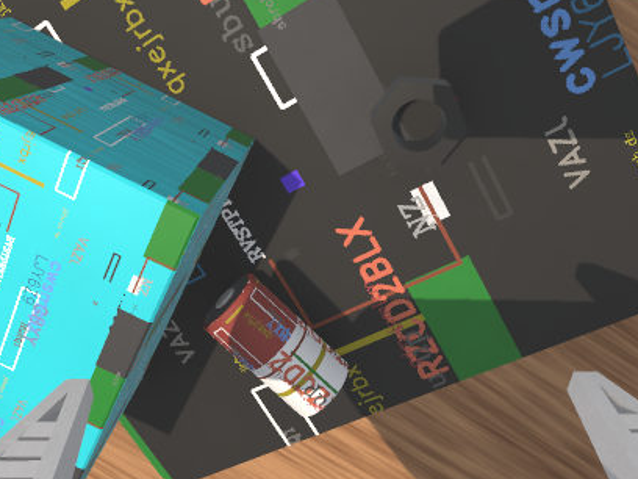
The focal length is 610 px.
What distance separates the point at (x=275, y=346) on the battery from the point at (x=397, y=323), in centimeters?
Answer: 4.9 cm
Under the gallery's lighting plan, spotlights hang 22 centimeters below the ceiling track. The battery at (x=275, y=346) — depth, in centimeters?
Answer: 21.1 cm
